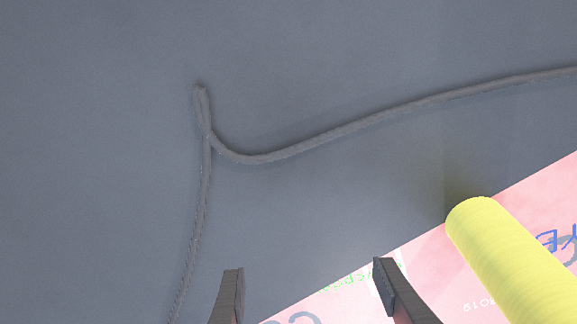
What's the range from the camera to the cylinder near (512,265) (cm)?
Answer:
13
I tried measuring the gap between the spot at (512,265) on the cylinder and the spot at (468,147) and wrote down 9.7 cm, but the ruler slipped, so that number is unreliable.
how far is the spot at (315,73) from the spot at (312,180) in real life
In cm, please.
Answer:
4.9
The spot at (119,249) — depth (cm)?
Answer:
17.2
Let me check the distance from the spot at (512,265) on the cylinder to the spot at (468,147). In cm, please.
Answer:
5.2
